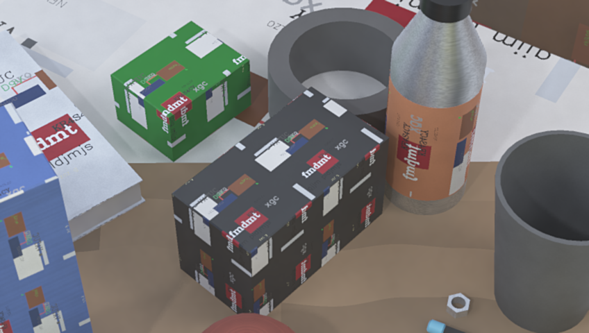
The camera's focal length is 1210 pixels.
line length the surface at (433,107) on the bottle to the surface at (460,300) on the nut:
0.12 meters
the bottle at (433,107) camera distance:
0.72 meters
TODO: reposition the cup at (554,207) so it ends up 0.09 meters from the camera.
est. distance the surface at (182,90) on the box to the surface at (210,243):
0.14 meters
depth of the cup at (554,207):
0.74 meters
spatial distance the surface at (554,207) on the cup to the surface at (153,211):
0.26 meters
